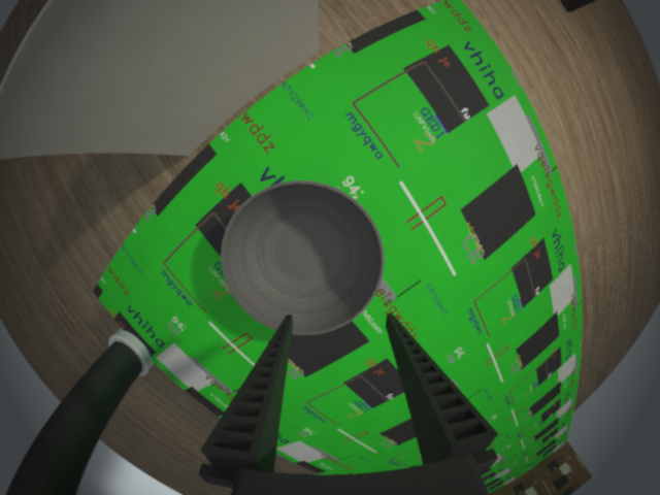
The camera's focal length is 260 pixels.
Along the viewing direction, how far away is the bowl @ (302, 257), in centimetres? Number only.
29.1
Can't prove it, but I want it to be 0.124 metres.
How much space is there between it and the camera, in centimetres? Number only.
29.1
